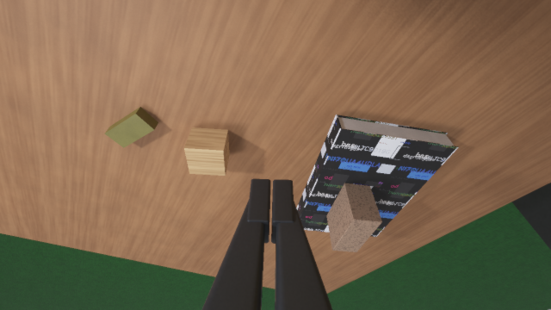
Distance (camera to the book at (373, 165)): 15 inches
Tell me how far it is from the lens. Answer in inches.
15 inches
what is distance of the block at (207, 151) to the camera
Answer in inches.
13.5 inches
